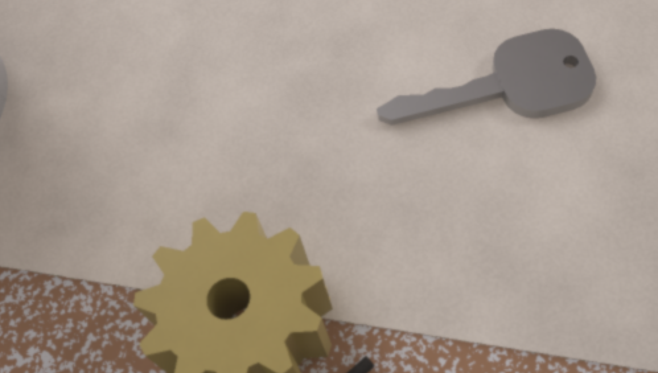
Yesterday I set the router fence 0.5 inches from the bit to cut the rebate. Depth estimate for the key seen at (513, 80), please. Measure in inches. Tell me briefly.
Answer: Roughly 7.8 inches from the viewpoint.
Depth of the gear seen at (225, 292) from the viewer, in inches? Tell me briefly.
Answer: It's 6.7 inches away.
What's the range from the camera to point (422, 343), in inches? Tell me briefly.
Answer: The camera is 6.8 inches from point (422, 343).
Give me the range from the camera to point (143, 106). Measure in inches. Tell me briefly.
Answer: It's about 8.4 inches away.
